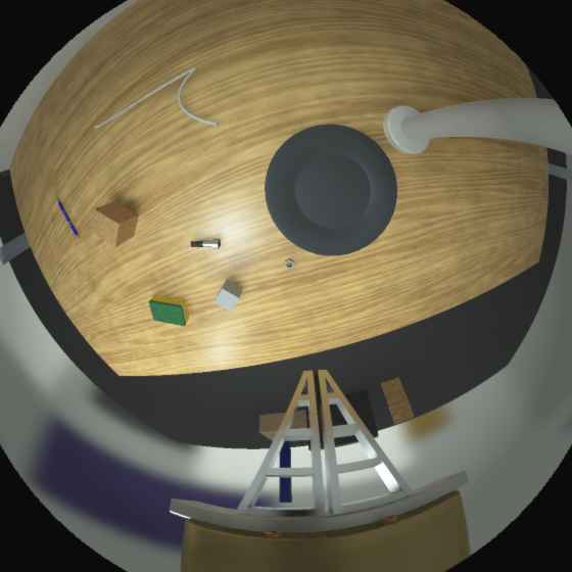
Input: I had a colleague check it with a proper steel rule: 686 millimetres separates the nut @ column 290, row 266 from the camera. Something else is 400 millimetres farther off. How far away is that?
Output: 1086 millimetres.
